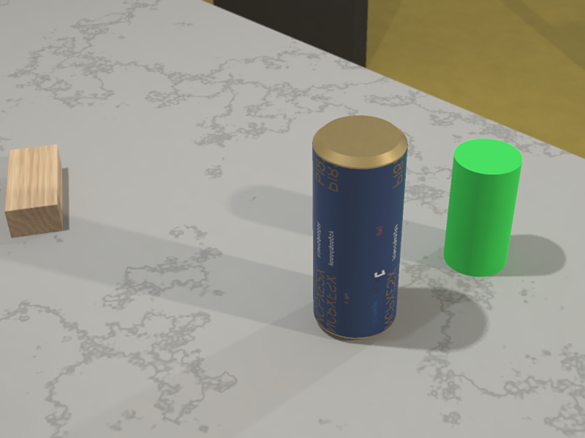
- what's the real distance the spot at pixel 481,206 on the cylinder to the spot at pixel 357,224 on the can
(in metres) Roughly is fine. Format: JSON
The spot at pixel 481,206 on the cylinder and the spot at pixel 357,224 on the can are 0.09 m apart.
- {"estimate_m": 0.09}
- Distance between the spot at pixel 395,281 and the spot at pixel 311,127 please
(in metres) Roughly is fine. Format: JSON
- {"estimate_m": 0.21}
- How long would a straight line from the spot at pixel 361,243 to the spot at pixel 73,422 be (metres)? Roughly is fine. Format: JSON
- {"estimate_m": 0.16}
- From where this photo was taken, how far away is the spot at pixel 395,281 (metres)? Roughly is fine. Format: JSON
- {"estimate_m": 0.44}
